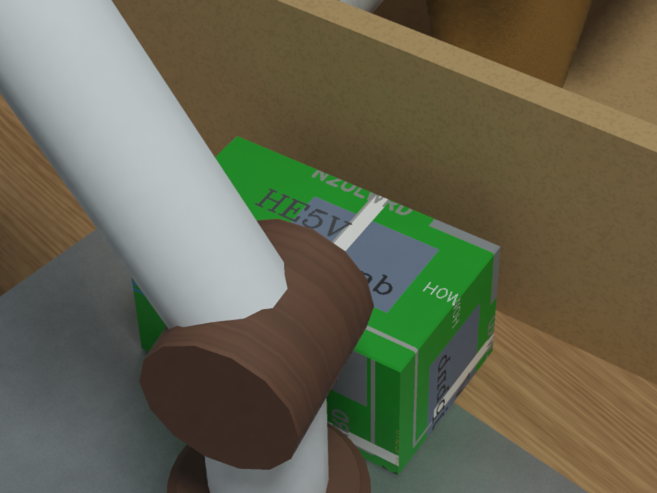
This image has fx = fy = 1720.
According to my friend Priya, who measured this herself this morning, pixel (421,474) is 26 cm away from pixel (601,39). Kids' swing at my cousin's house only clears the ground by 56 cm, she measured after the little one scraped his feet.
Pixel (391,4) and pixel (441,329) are 25.5 cm apart.
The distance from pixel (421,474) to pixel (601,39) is 26 cm.
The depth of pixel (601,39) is 78.2 cm.
